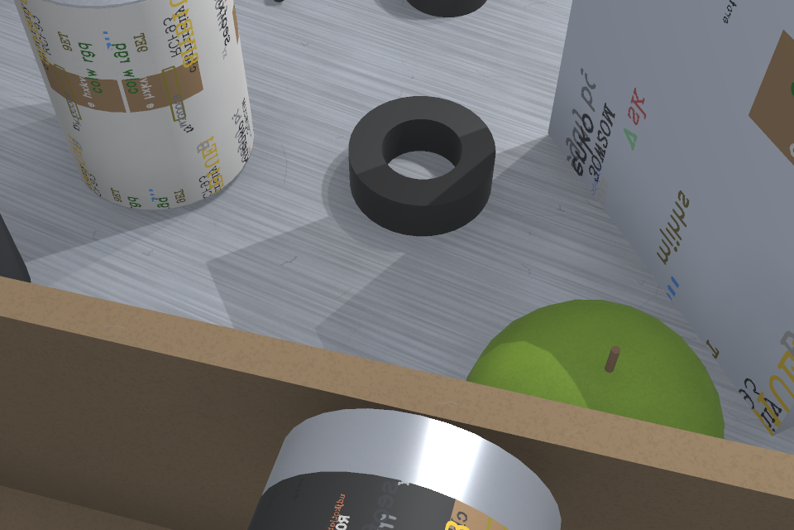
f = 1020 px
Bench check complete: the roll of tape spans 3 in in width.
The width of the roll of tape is 3 in.
